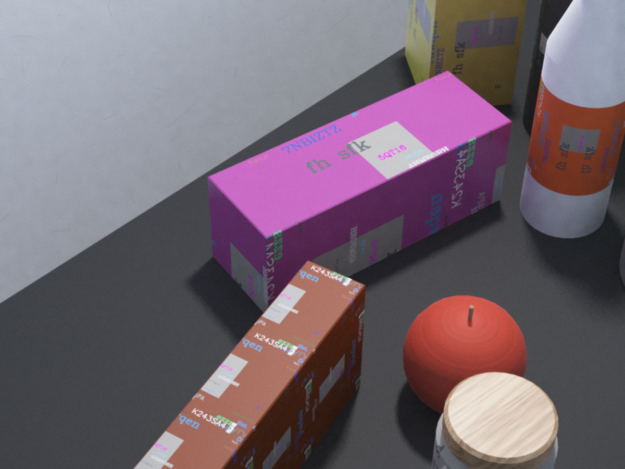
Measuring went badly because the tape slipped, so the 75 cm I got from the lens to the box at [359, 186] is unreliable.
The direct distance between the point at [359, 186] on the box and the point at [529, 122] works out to 20.5 cm.
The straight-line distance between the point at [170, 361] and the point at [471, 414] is 24.6 cm.
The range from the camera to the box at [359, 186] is 80.4 cm.
